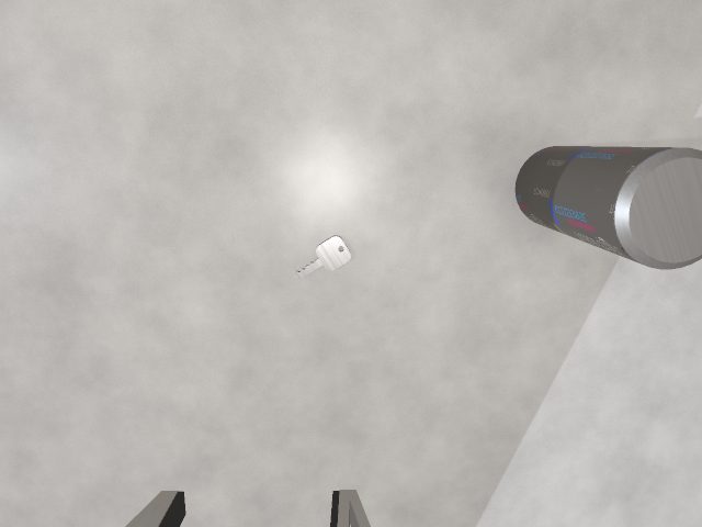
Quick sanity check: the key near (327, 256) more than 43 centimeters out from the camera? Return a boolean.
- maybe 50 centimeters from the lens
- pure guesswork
False
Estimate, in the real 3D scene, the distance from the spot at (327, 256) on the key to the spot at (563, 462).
24 centimeters
